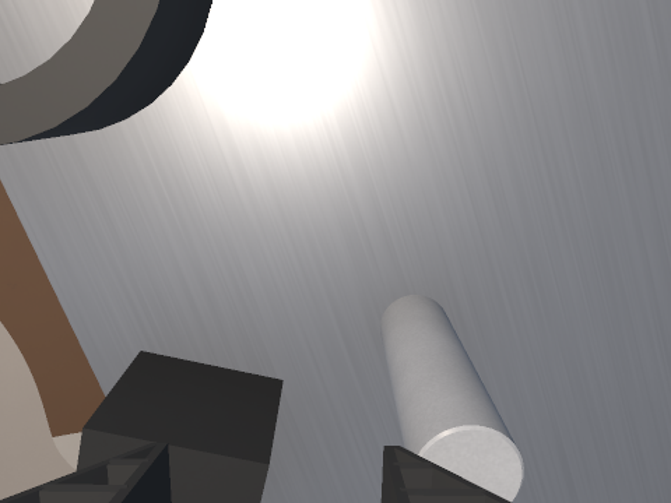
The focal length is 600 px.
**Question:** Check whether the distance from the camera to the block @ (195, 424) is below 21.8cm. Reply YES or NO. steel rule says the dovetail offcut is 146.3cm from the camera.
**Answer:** YES

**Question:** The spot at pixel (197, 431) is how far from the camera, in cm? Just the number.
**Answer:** 16.1

